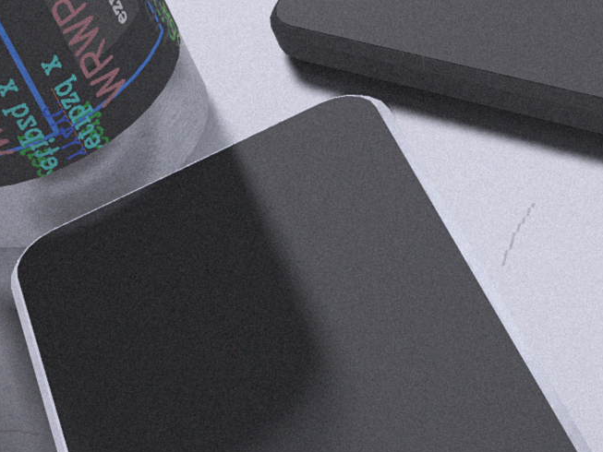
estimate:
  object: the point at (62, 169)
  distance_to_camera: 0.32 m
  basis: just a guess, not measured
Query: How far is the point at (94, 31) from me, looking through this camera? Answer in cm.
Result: around 38.6 centimetres
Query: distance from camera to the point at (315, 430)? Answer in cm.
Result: around 33 centimetres
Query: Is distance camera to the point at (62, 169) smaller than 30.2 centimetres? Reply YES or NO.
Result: NO
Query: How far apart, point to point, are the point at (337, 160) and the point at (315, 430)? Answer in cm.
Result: around 6.5 centimetres
